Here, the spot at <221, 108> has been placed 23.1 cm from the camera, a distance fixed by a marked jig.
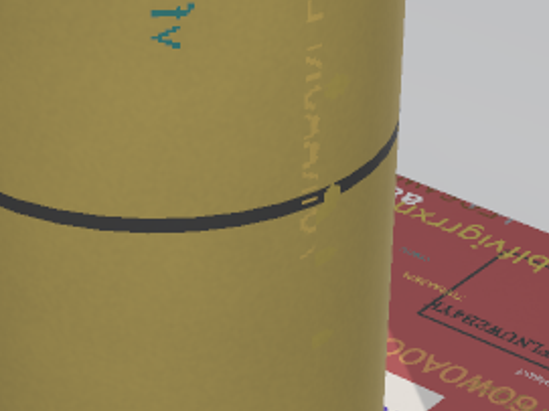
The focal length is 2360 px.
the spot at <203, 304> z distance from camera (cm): 24.2
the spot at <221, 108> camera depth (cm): 23.1
